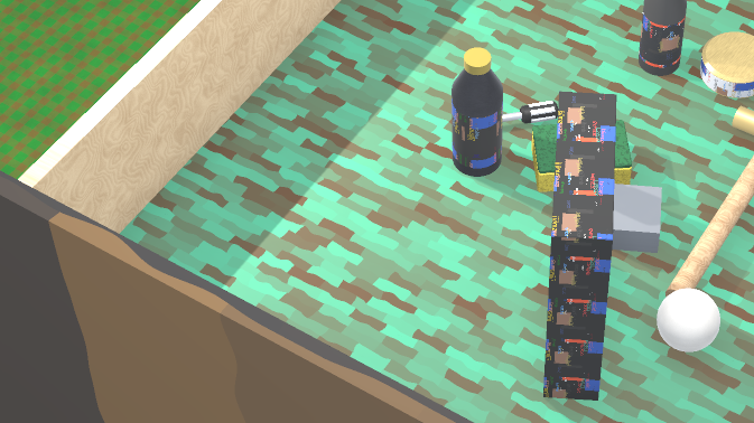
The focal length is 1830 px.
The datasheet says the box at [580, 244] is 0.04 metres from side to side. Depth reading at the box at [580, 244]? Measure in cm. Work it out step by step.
Real span = 4.0 cm (your figure)
Edge pixels: (552, 244), (611, 247)
Apparent span = sqrt((611 - 552)**2 + (247 - 244)**2) = 59 px
Depth = focal length * real span / apparent span = 1830 * 4.0 / 59 = 124.1 cm
